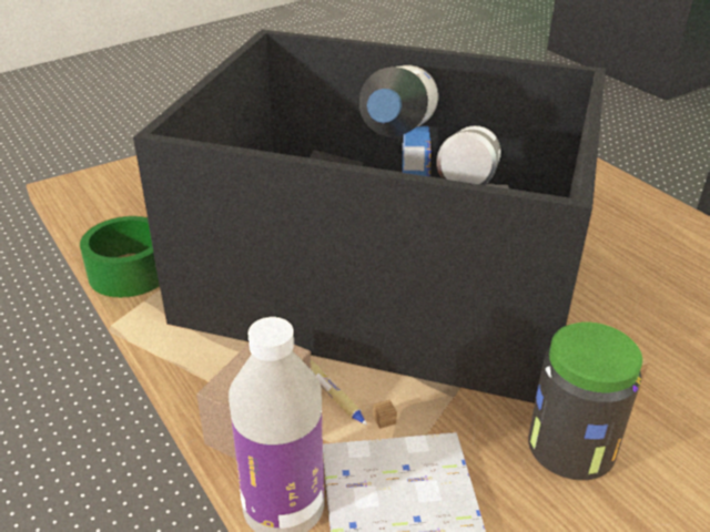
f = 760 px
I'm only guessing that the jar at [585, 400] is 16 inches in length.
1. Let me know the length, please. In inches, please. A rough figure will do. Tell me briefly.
Roughly 5 inches at its longest.
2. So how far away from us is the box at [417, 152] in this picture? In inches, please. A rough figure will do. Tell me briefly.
About 32 inches.
